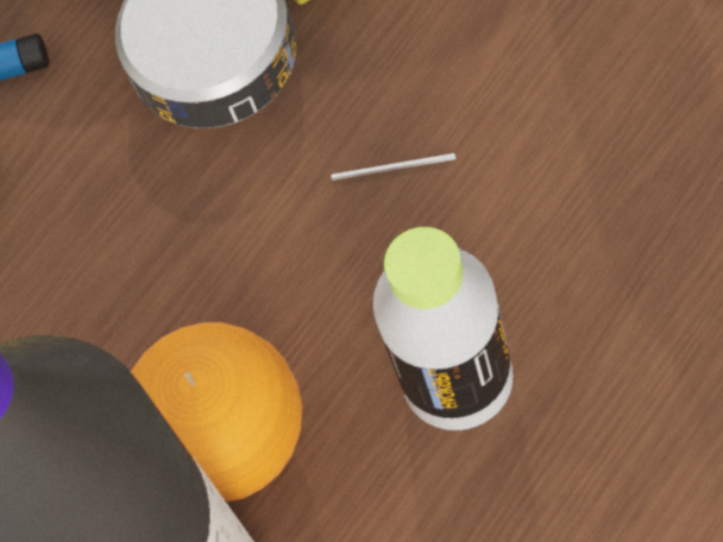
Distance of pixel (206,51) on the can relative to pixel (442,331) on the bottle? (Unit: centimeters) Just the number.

22.4

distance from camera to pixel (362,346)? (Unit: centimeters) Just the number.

90

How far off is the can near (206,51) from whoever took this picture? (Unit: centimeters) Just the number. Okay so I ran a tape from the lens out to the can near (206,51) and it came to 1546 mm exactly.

154.6

